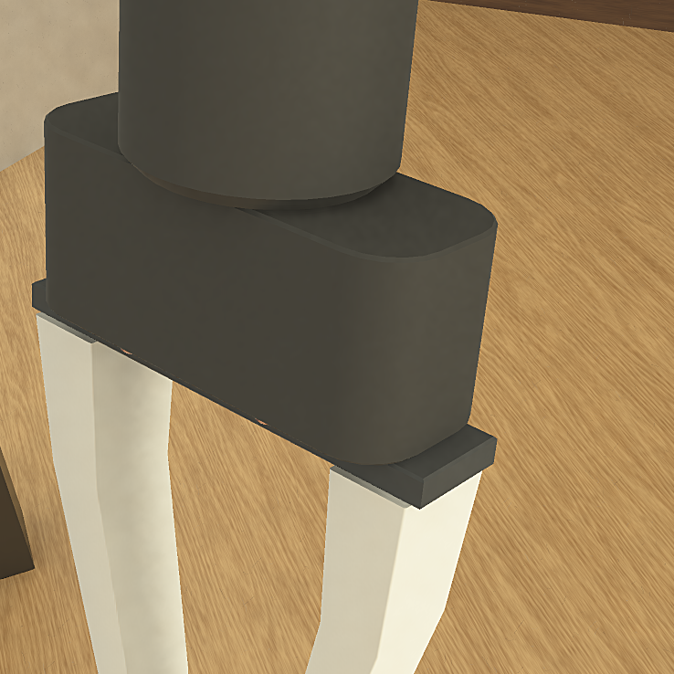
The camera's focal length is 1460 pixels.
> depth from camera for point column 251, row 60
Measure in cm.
21.9
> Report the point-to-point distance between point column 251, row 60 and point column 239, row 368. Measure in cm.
5.4
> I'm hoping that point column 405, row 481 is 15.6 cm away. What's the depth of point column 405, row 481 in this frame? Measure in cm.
23.7
